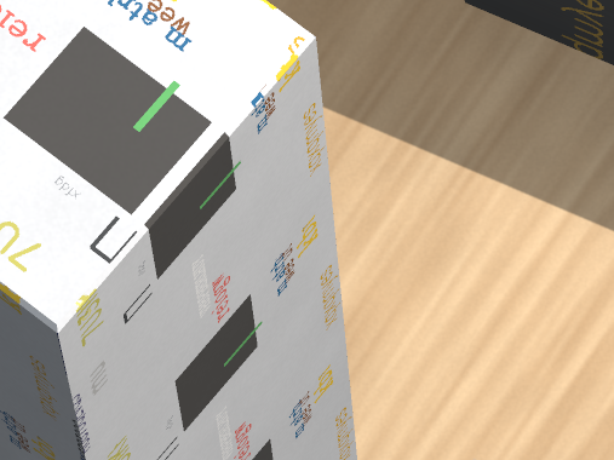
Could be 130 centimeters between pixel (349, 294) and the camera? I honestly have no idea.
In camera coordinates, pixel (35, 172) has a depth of 95 centimeters.
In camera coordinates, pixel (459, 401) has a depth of 123 centimeters.
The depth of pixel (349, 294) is 124 centimeters.
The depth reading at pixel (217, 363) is 103 centimeters.
